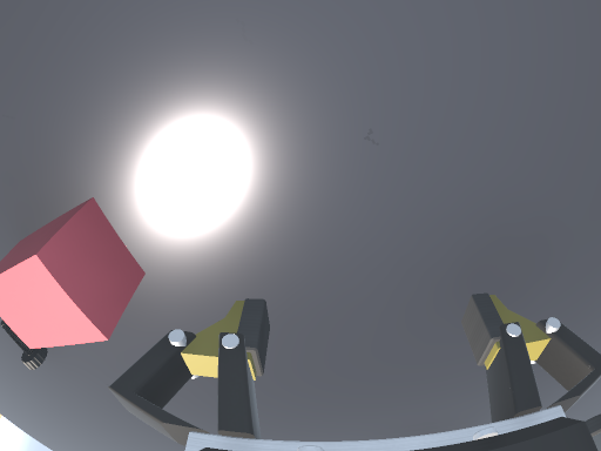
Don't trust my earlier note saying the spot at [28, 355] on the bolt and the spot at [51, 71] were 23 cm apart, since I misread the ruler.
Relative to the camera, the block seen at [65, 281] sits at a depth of 7.9 cm.
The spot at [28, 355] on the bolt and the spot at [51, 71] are 16.9 cm apart.
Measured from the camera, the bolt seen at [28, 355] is 14.7 cm away.
